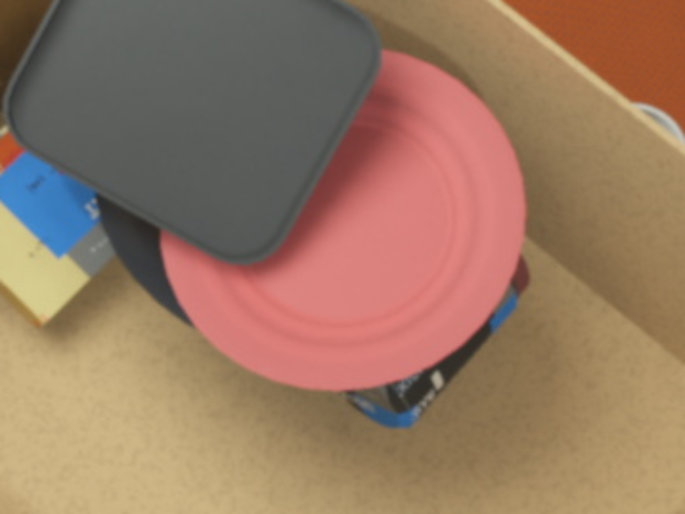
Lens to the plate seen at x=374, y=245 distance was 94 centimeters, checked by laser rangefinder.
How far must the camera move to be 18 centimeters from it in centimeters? 76 centimeters
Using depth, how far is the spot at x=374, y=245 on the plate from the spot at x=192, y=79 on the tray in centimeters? 14.1 centimeters
